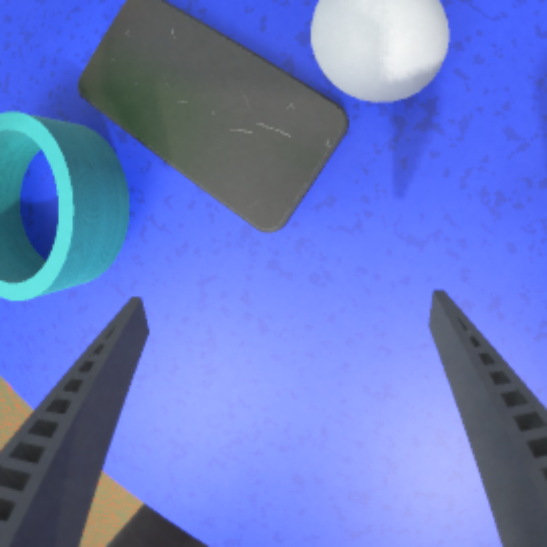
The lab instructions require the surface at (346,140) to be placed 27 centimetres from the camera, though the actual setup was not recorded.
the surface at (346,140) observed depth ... 20.2 centimetres
